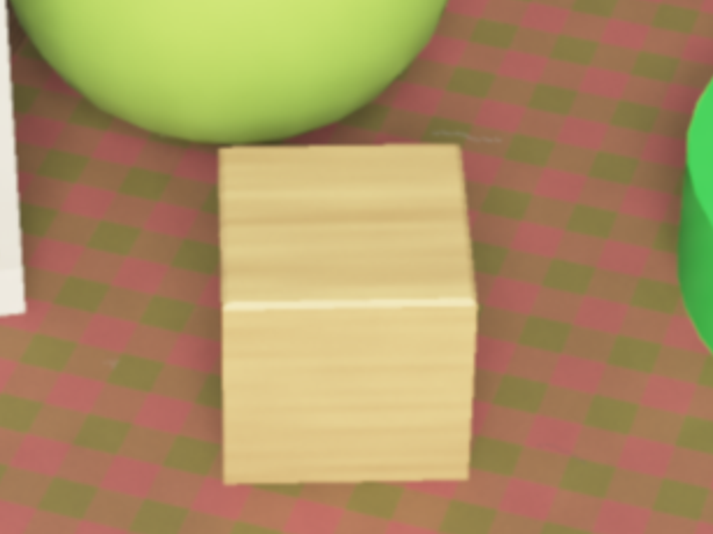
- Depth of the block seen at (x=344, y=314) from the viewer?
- Roughly 51 centimeters from the viewpoint.
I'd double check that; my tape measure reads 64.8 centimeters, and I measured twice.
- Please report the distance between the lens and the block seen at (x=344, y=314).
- I'll go with the given 64.8 centimeters.
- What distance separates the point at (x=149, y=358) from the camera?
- 70.5 centimeters.
